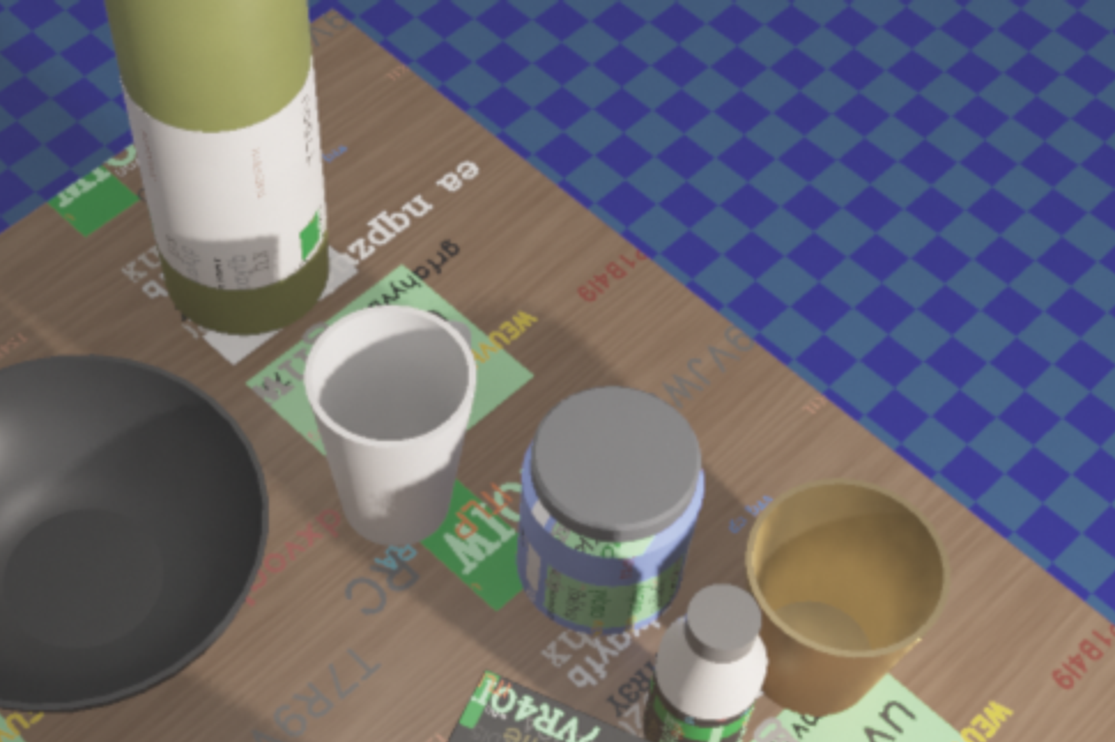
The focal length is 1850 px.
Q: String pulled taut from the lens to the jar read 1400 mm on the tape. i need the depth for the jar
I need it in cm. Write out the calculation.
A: Distance from the camera = 140.0 cm (your figure)
Answer: 140.0 cm
